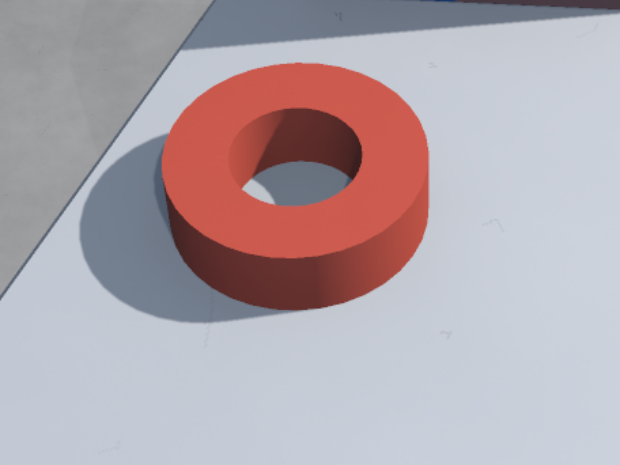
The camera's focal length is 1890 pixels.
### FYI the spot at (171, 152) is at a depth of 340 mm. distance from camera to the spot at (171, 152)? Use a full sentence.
The distance between the lens and the spot at (171, 152) is 340 mm.

